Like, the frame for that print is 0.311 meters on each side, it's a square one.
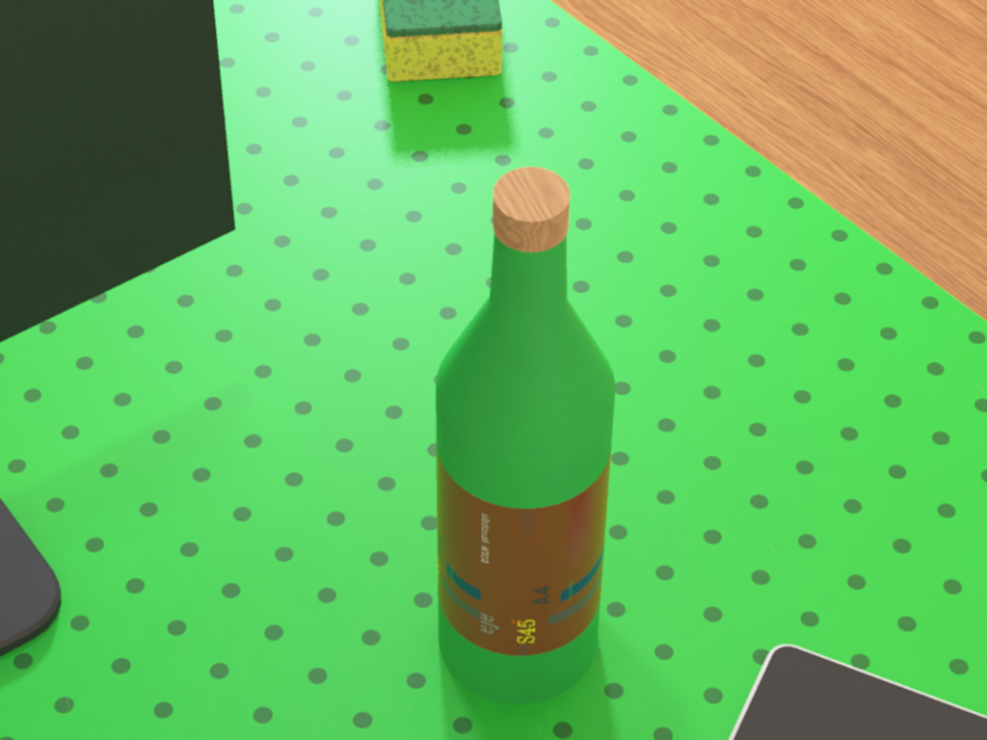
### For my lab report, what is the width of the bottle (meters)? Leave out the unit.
0.074

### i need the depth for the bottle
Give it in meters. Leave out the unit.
1.061

